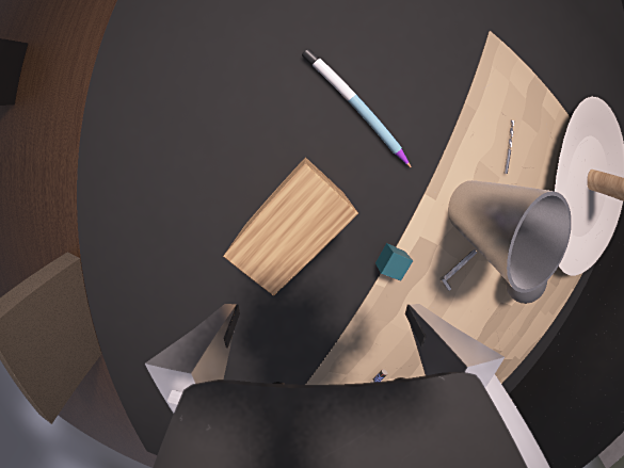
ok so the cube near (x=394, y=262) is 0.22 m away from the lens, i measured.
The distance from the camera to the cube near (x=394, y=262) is 0.22 m.
